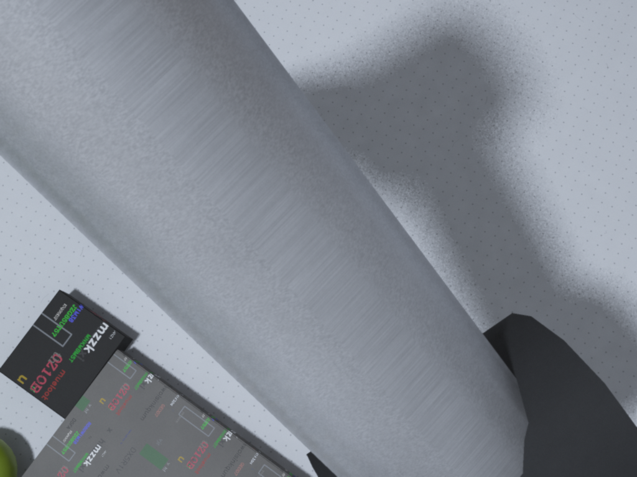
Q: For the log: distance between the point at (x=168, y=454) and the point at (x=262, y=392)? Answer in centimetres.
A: 44.1 cm
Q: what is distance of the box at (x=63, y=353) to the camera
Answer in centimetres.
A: 68.1 cm
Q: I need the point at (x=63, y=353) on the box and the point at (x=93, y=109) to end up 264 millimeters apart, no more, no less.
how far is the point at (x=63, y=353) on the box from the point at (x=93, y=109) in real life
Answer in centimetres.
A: 53.4 cm
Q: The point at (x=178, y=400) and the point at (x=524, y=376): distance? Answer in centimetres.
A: 42.3 cm
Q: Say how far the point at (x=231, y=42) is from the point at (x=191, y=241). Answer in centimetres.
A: 5 cm
